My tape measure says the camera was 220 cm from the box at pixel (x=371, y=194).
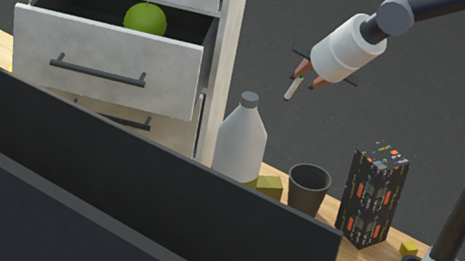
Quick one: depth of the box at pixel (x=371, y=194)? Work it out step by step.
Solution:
Distance from the camera = 220.0 cm (from the question)
No estimate is needed, so the answer is 220.0 cm.
